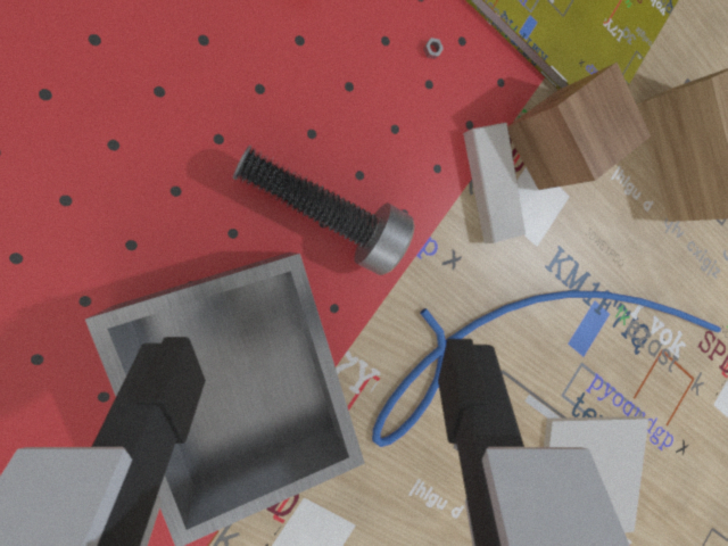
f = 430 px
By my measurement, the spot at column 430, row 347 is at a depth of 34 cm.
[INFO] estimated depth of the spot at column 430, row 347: 34 cm
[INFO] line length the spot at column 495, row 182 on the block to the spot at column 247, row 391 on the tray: 24 cm
